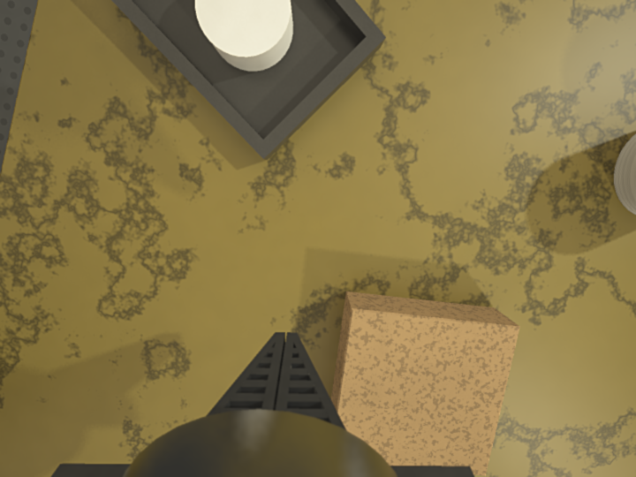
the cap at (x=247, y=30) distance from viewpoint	0.165 meters.
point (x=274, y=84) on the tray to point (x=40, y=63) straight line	0.123 meters.
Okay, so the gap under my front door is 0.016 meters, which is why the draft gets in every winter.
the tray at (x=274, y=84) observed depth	0.193 meters.
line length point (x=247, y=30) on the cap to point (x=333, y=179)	0.083 meters.
